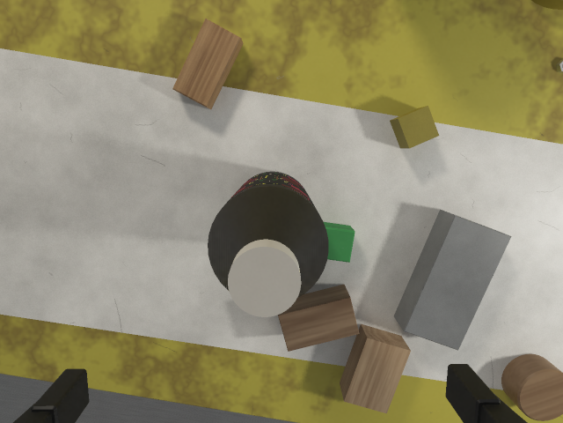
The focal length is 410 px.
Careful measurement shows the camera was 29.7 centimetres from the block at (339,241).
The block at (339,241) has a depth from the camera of 29.7 centimetres.
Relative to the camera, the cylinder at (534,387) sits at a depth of 31.4 centimetres.
